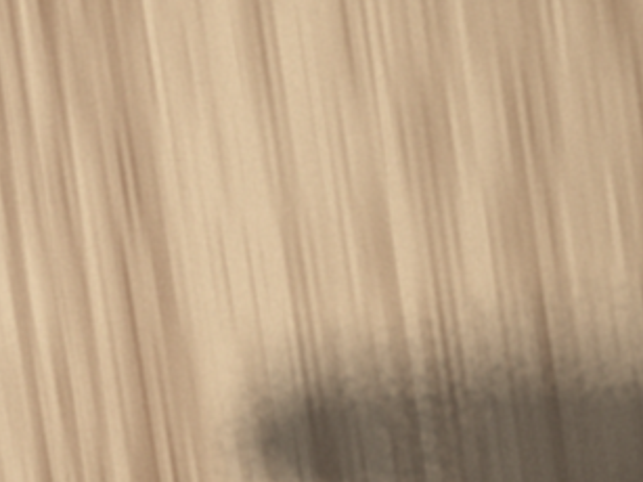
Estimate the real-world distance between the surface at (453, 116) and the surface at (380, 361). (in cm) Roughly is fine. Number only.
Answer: 6
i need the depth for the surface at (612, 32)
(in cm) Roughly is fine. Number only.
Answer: 22
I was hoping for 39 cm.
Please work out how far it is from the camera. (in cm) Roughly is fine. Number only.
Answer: 22
